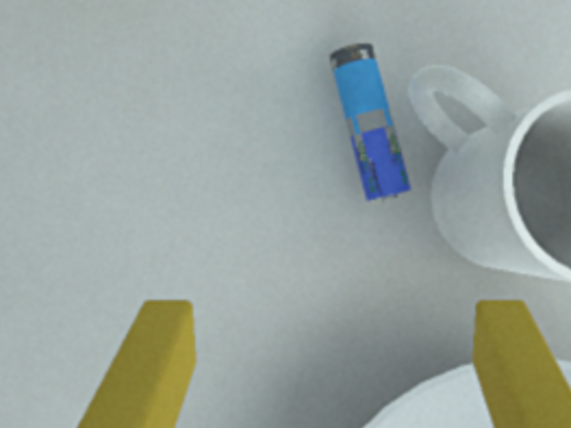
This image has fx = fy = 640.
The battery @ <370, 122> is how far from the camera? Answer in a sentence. Relative to the camera, the battery @ <370, 122> sits at a depth of 11 in.
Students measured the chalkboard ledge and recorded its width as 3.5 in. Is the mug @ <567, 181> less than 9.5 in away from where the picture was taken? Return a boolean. false
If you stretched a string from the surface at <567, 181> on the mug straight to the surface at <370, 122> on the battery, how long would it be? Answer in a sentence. The straight-line distance between the surface at <567, 181> on the mug and the surface at <370, 122> on the battery is 3.8 in.
